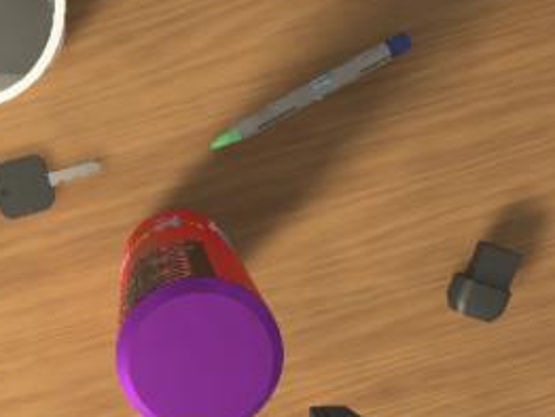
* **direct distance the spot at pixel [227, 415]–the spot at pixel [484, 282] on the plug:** 180 mm
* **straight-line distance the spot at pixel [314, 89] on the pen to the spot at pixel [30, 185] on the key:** 138 mm
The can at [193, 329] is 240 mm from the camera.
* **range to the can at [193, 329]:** 240 mm
